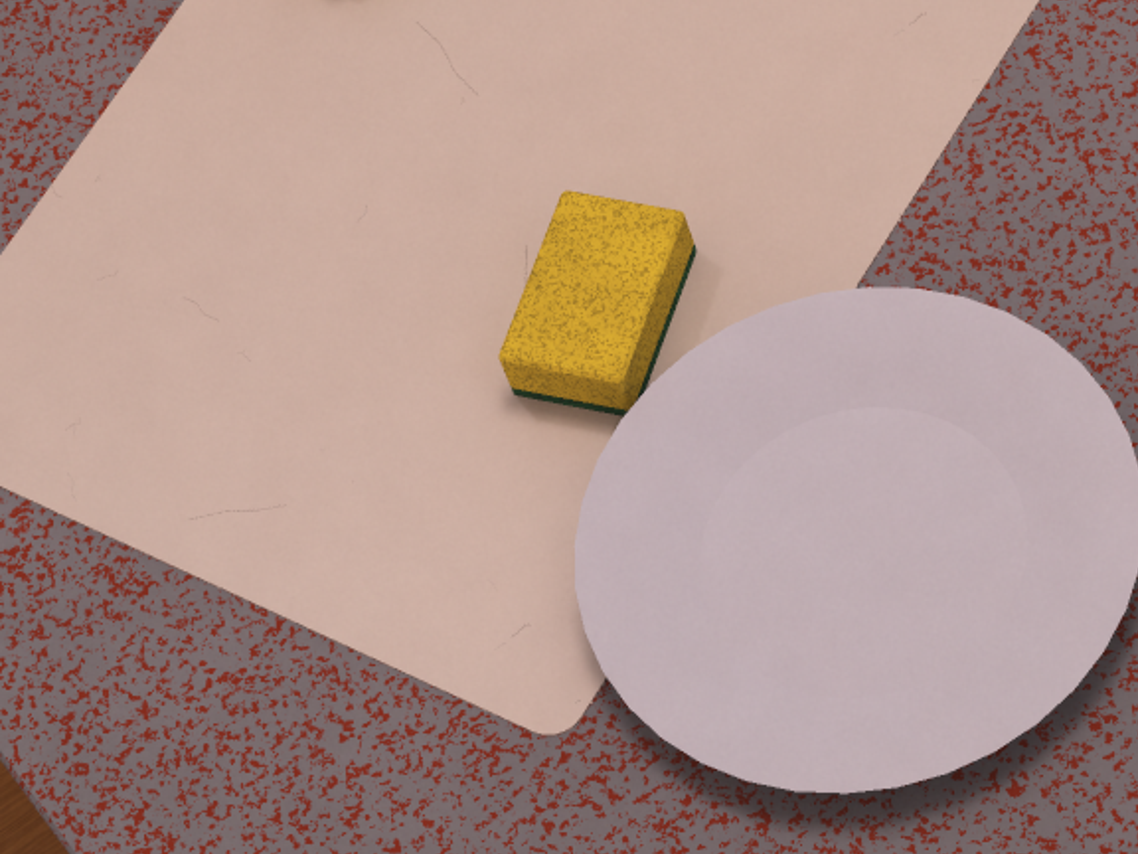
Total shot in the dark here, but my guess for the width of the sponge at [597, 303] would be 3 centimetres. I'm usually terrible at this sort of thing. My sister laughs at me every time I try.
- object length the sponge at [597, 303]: 10 centimetres
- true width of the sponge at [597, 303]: 7 centimetres
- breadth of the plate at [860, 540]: 27 centimetres
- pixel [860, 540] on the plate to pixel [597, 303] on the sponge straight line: 18 centimetres
